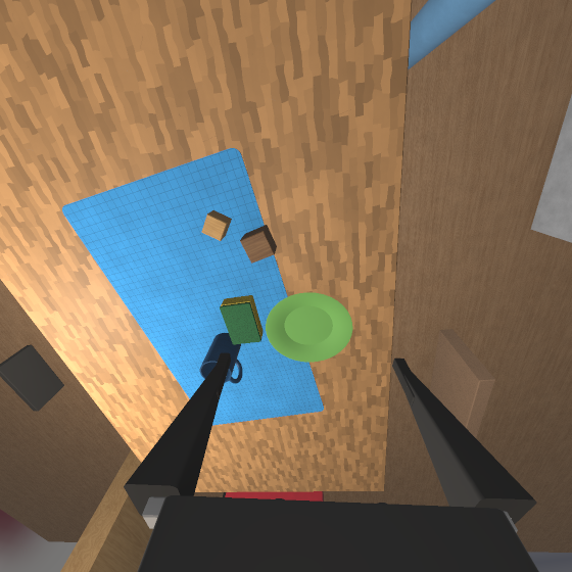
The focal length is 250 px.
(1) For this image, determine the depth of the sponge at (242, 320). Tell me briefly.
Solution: Estimated at 51.1 cm.
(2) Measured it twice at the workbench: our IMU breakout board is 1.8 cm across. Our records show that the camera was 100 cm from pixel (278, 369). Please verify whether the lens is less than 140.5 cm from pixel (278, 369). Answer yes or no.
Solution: yes
